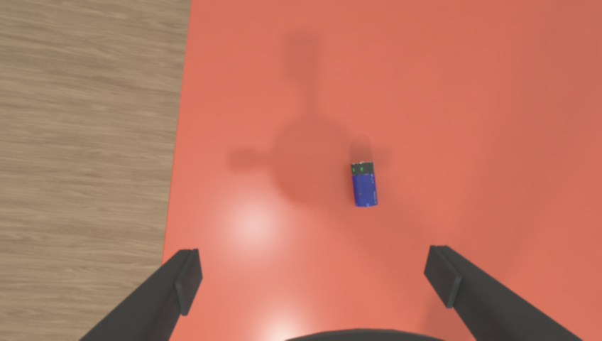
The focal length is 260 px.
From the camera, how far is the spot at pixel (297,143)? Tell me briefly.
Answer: Seen from the camera, the spot at pixel (297,143) lies at a depth of 301 mm.
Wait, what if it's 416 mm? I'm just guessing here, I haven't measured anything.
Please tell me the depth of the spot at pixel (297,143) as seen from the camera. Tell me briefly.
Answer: Relative to the camera, the spot at pixel (297,143) sits at a depth of 301 mm.
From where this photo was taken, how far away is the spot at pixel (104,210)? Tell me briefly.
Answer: Seen from the camera, the spot at pixel (104,210) lies at a depth of 890 mm.
